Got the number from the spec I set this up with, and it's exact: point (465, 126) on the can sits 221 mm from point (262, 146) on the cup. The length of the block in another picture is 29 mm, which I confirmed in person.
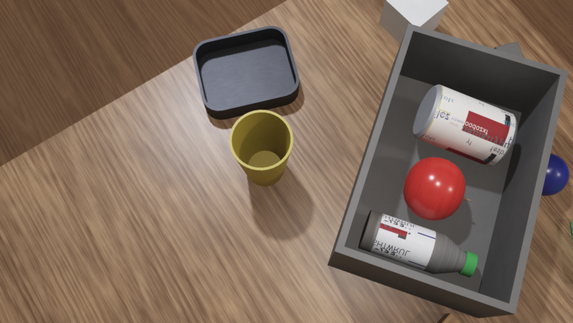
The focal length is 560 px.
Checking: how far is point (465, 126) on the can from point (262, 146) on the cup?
221 mm
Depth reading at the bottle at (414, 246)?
570 mm
